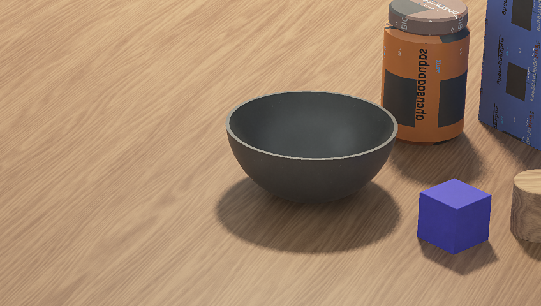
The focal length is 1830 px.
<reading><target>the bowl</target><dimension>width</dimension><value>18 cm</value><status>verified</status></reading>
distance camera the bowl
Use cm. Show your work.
Actual size ≈ 18.0 cm (as stated)
Edges: (229, 143), (391, 150)
Size in the image = √((391 − 229)² + (150 − 143)²) = 162 px
Depth = focal length × actual size ÷ size in the image = 1830 × 18.0 ÷ 162 = 203.3 cm
